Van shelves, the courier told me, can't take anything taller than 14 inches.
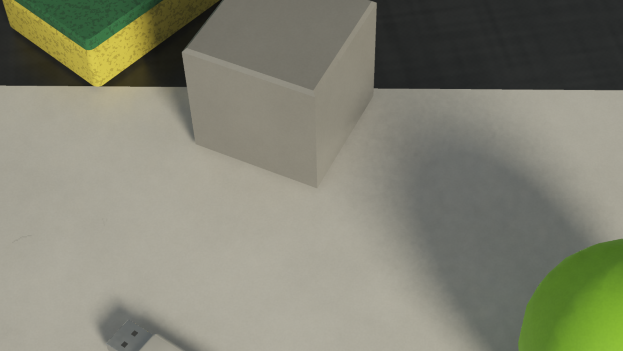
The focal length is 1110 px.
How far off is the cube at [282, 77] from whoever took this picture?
15.5 inches.
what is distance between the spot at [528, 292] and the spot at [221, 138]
5.1 inches.
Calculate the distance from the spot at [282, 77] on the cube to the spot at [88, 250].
3.9 inches.
